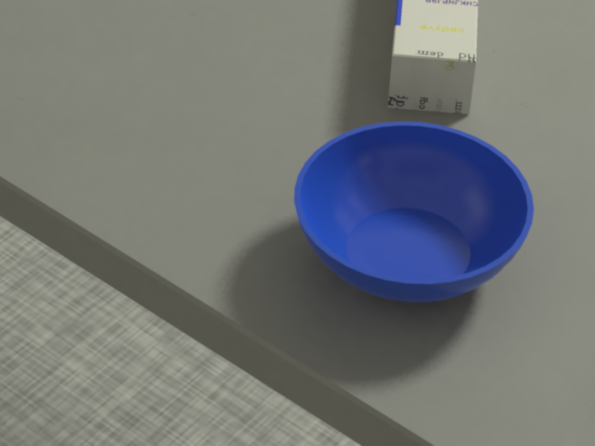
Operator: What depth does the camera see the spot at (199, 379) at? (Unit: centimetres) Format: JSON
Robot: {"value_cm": 183.7}
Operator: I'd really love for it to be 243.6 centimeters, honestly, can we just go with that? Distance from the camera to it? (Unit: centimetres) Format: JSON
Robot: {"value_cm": 183.7}
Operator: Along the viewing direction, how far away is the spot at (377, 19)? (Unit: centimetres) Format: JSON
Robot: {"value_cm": 102}
